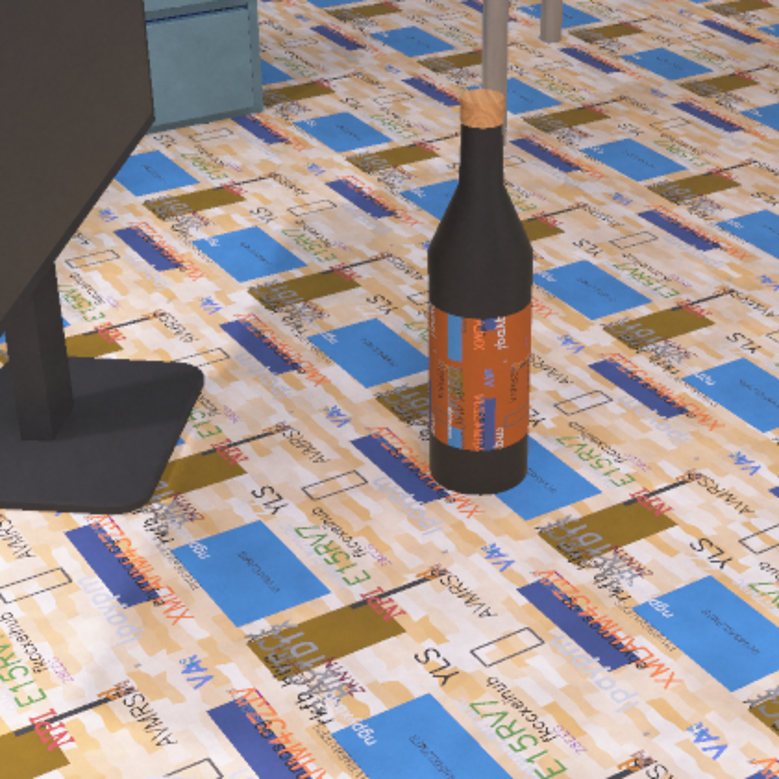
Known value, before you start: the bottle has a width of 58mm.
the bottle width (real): 58mm
